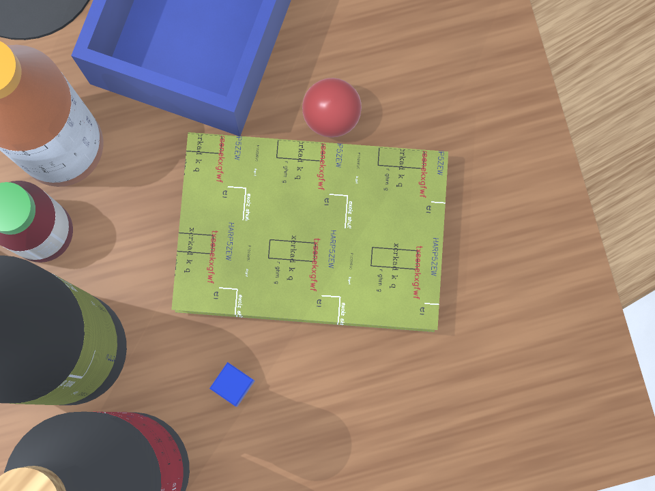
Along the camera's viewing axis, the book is 78 cm out.
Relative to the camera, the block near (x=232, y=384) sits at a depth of 77 cm.
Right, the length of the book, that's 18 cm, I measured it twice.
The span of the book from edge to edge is 12 cm.
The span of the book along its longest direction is 18 cm.
